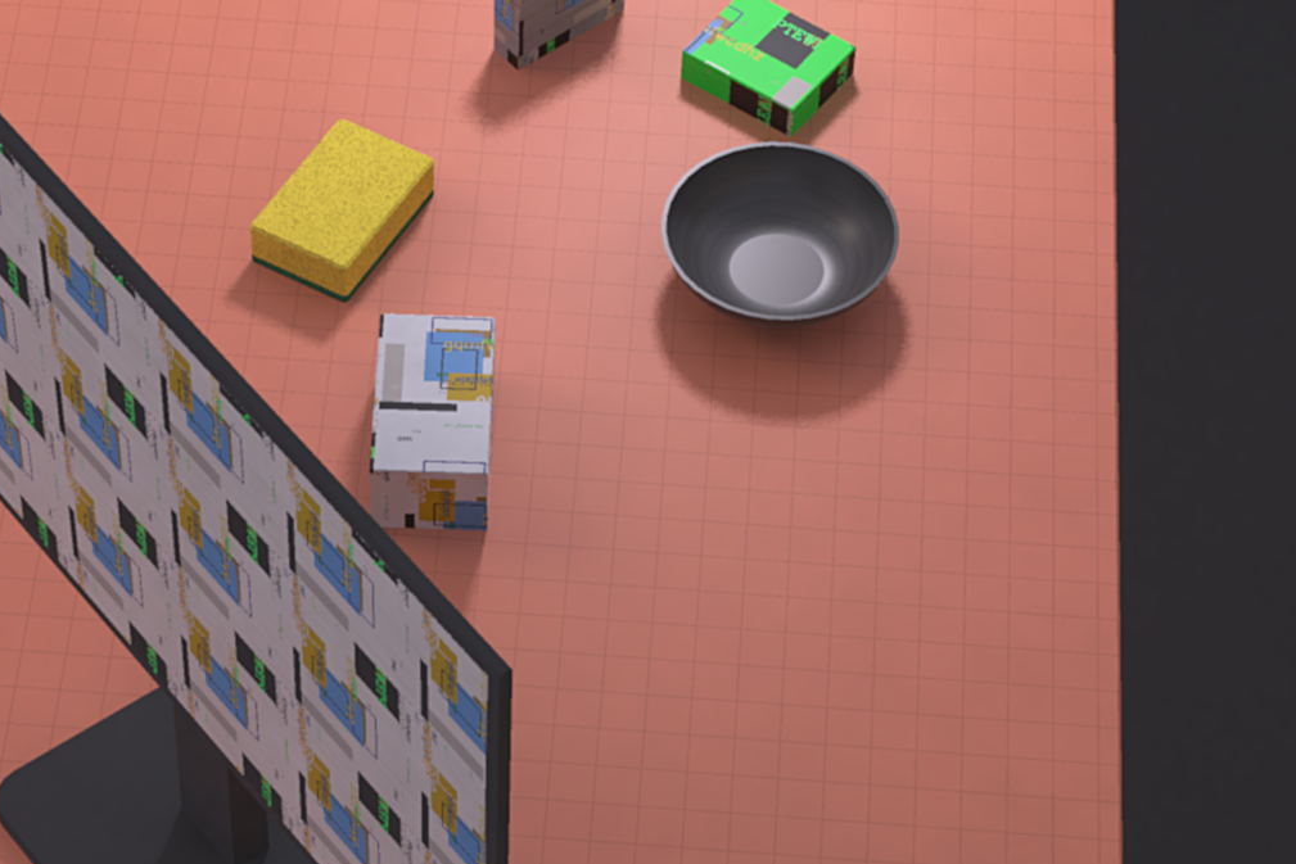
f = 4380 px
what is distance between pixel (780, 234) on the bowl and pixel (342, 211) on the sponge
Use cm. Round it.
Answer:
29 centimetres.
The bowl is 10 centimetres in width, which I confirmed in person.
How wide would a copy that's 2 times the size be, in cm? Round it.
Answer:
20 centimetres.
